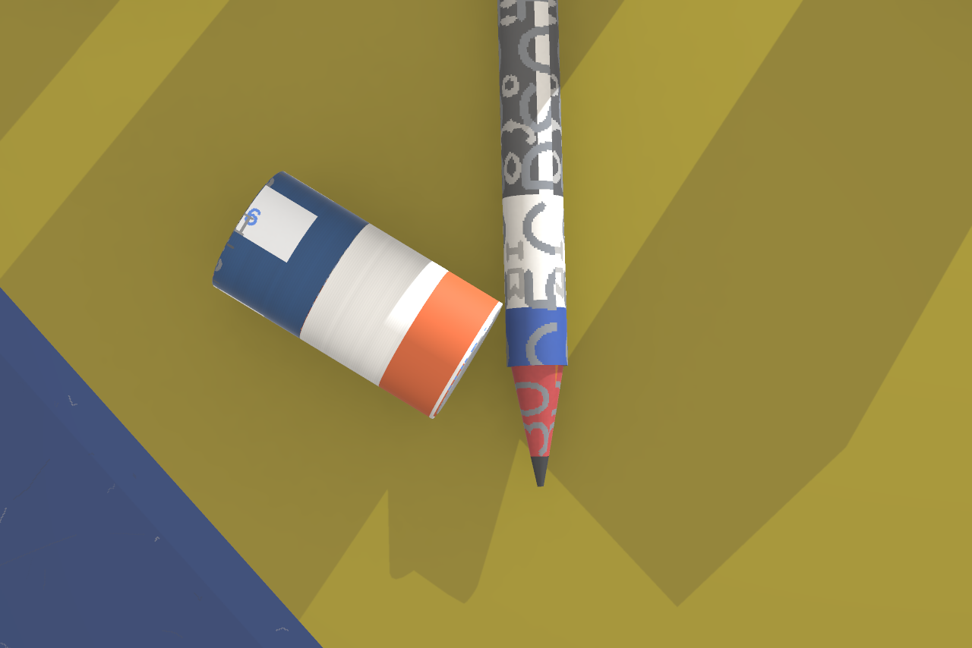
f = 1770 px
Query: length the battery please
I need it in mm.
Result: approximately 50 mm
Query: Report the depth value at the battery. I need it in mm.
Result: approximately 328 mm
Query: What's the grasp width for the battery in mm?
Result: approximately 25 mm
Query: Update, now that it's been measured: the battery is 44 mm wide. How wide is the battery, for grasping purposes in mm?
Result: 44 mm
